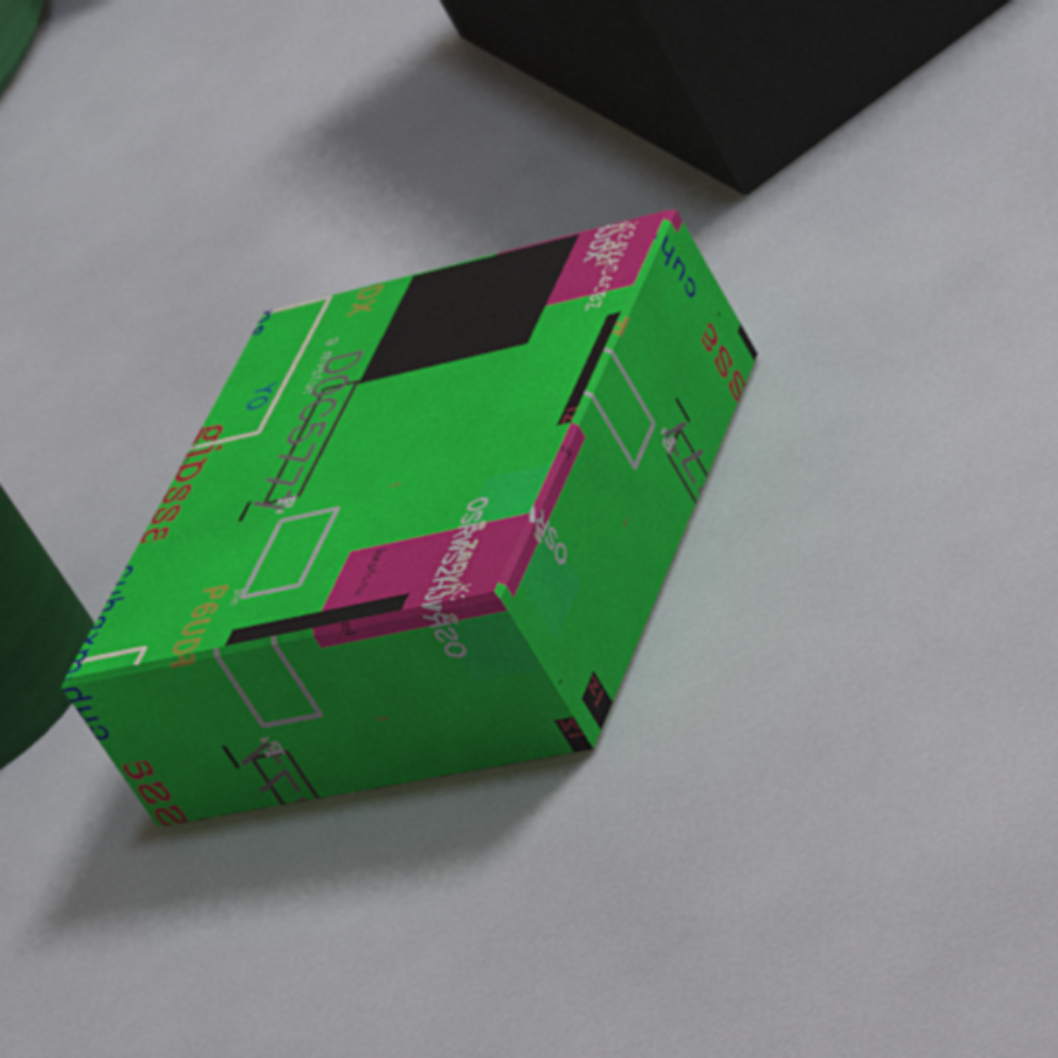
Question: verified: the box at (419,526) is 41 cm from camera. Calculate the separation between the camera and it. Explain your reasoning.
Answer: Distance ≈ 41.0 cm (as stated)
There's nothing to calculate: the depth is 41.0 cm.
